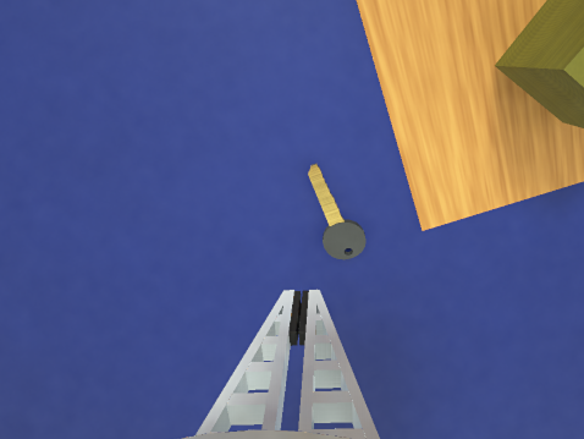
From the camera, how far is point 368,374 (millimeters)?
Roughly 188 mm from the viewpoint.
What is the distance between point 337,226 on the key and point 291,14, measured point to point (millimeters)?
~85 mm
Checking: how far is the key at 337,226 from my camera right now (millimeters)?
Maybe 141 mm.
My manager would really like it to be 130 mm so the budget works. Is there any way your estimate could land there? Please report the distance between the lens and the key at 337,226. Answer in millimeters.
It's 141 mm away.
